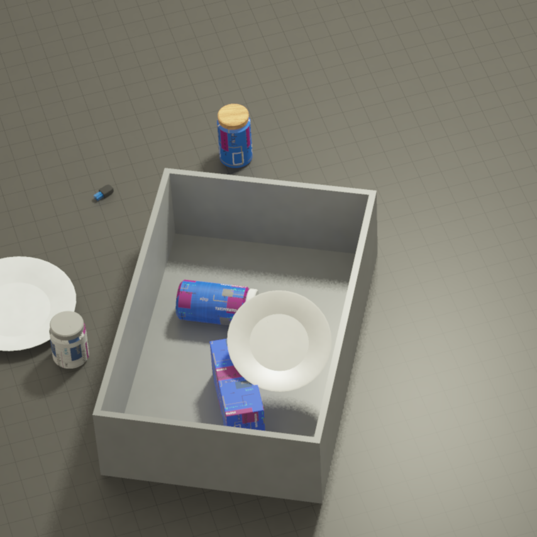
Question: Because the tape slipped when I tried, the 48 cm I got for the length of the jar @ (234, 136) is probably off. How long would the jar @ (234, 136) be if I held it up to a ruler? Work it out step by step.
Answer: Distance from the camera ≈ 561.2 cm
Endpoints: (232, 104), (236, 167)
Apparent size = sqrt((236 - 232)^2 + (167 - 104)^2) = 63 px
Focal length ≈ 2900 px
Physical size = distance from the camera * apparent size / focal length = 561.2 * 63 / 2900 = 12.2 cm
